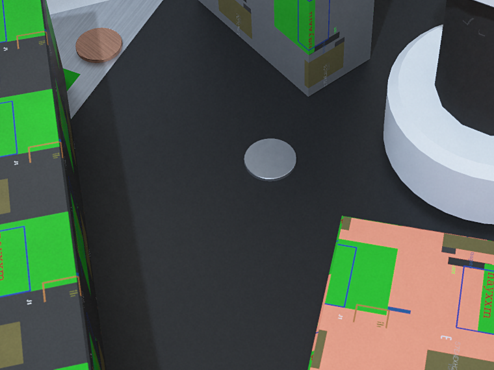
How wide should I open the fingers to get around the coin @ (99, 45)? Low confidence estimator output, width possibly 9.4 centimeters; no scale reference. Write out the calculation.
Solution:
Distance: about 48.5 cm
Endpoints: (75, 45), (121, 45)
Size in pixels = 121 - 75 = 46 px
Focal length: about 1060 px
Real size = distance * size in pixels / focal length = 48.5 * 46 / 1060 = 2.1 cm
